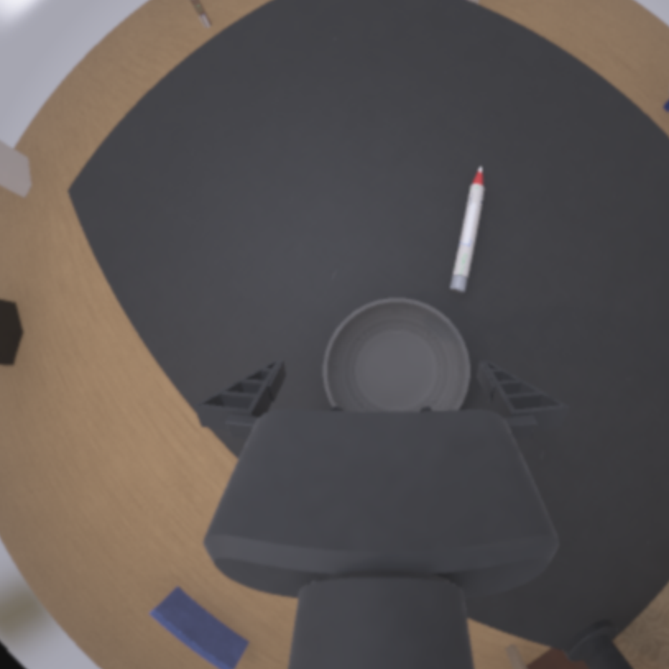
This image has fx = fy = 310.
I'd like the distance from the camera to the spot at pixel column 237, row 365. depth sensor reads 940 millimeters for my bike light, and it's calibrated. 312 millimeters
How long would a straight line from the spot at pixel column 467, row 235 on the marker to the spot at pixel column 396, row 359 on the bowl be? 135 millimeters
